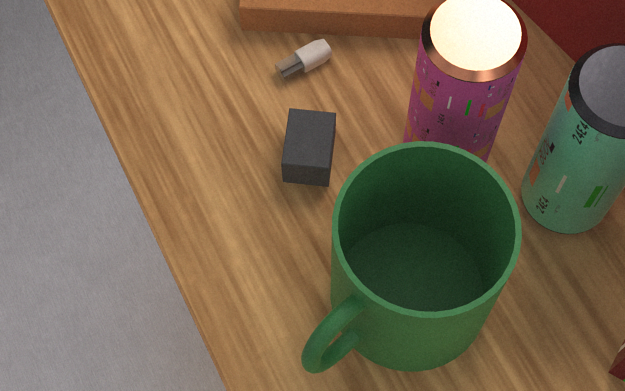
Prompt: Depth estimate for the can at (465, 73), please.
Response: 47.9 centimetres.

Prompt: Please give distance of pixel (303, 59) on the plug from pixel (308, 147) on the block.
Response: 7 centimetres.

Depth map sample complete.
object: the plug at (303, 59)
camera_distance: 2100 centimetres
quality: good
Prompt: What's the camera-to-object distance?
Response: Roughly 62.2 centimetres. The 2100 centimetres figure must have the wrong number or unit.

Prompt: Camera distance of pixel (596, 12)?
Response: 58.3 centimetres.

